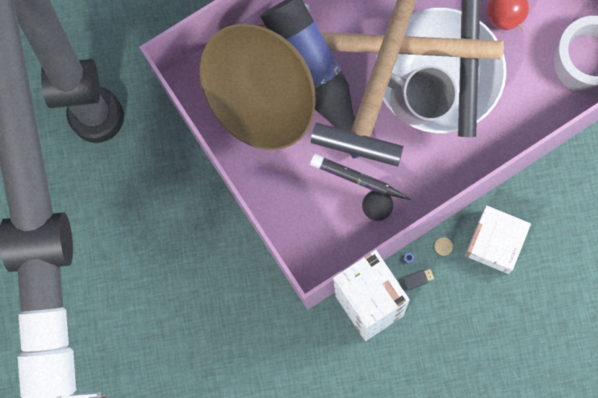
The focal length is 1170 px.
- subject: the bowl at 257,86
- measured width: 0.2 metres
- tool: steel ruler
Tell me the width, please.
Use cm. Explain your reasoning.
Actual span = 20.0 cm (your figure)
No estimate is needed, so the answer is 20.0 cm.
